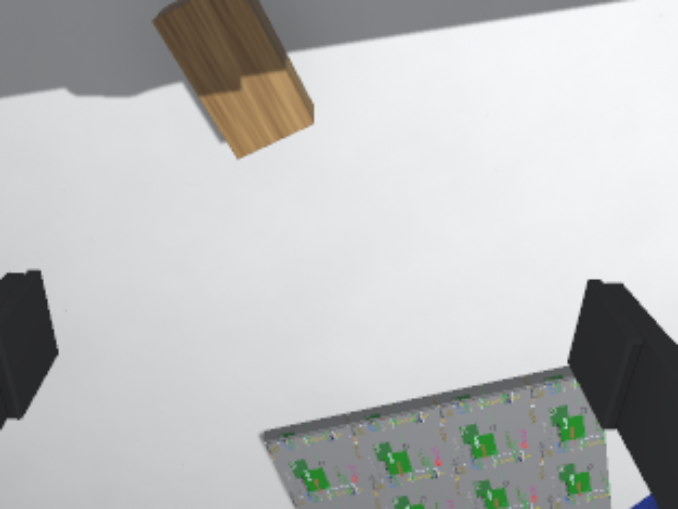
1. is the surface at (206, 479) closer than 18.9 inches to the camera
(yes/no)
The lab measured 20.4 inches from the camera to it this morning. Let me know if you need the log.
No
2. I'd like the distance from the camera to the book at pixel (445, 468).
19.9 inches from the camera.
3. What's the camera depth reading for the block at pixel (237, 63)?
It's 11.7 inches away.
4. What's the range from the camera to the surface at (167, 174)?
That's 14.2 inches.
